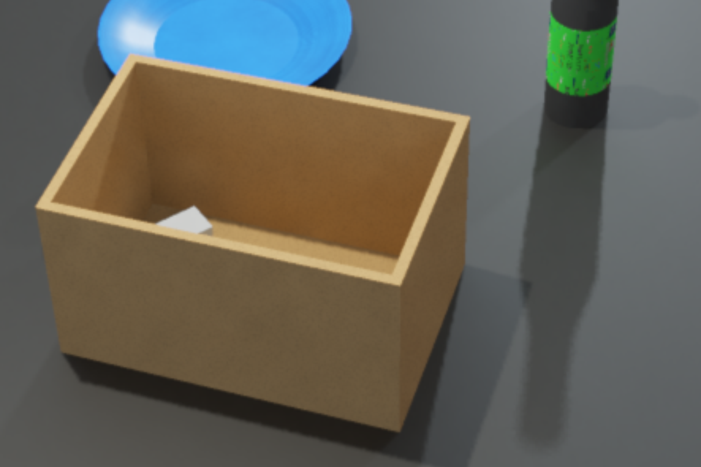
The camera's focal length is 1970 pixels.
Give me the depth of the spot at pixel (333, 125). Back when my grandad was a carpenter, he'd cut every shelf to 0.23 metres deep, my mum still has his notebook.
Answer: 1.66 metres
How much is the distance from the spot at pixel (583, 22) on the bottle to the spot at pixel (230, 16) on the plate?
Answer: 0.39 metres
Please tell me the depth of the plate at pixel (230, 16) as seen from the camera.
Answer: 1.98 metres
